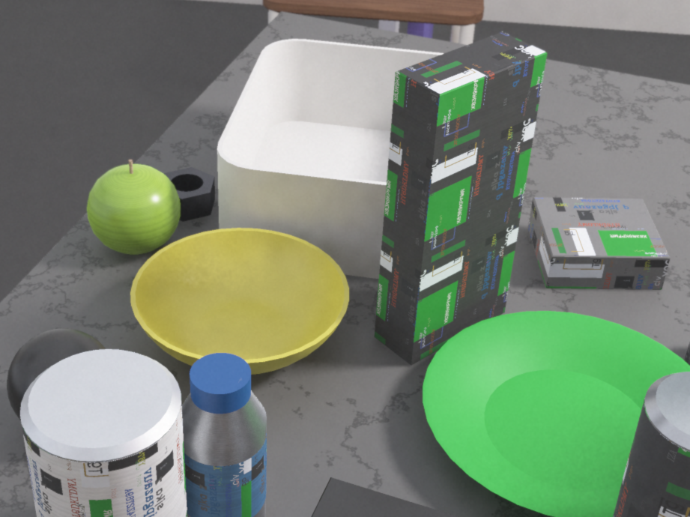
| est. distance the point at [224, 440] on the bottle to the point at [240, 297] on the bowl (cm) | 21 |
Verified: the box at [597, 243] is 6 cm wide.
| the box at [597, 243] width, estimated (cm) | 6 |
